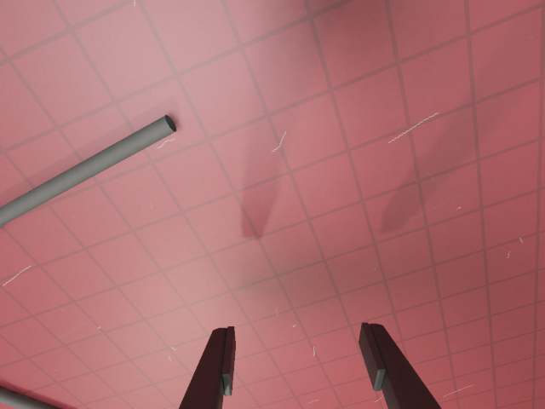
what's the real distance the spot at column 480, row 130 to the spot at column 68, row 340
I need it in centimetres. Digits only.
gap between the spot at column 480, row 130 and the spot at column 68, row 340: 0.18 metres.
18
